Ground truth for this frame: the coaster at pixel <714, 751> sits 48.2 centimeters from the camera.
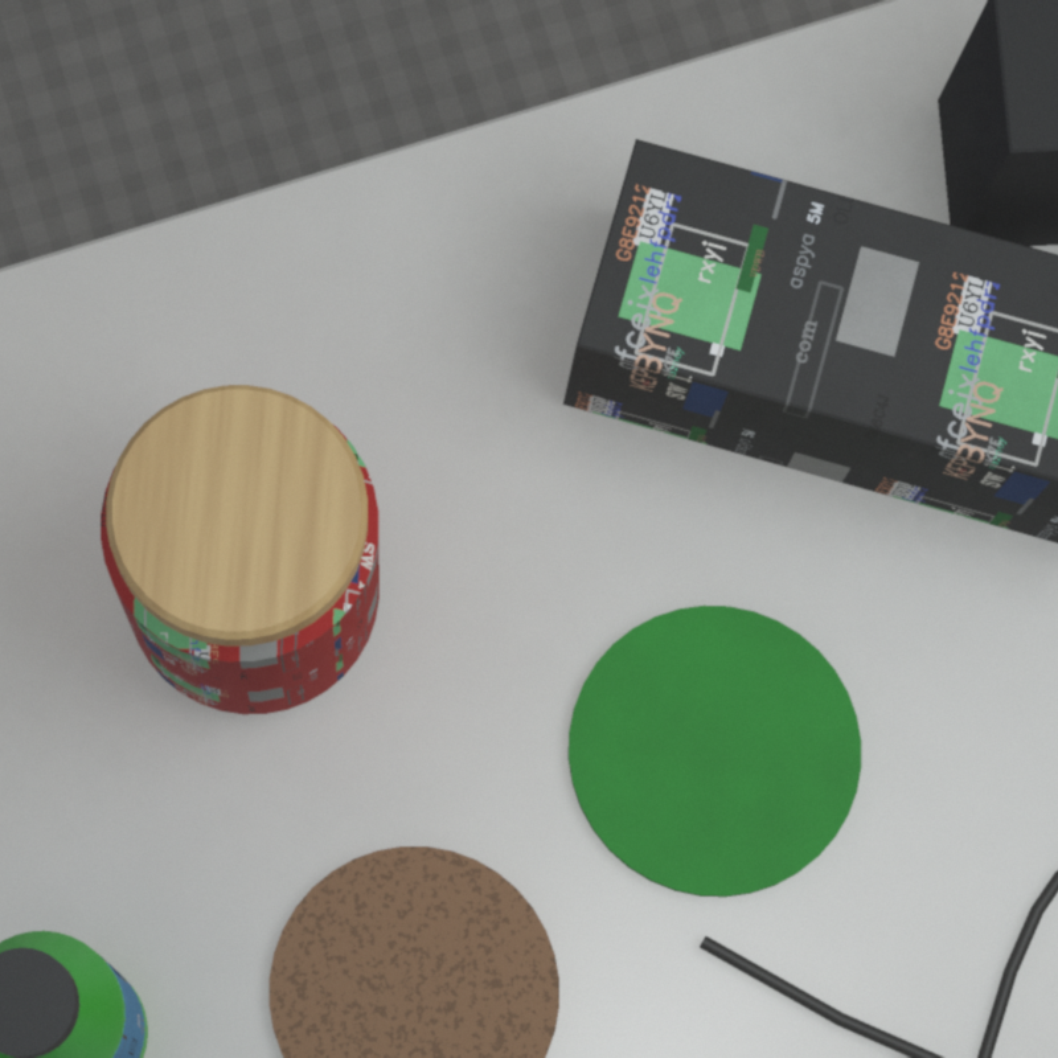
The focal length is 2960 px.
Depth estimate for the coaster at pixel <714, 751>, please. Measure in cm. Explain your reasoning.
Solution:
Distance from the camera: about 48.2 cm (given)
So the depth is 48.2 cm.
